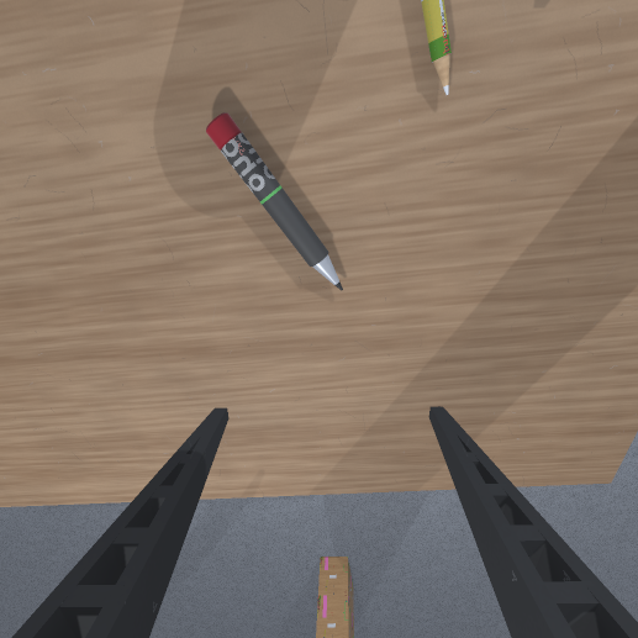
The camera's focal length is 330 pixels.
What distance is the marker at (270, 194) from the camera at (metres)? approx. 0.188 metres
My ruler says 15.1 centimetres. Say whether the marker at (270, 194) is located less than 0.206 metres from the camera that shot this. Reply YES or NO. YES
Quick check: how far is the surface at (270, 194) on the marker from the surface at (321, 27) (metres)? approx. 0.064 metres
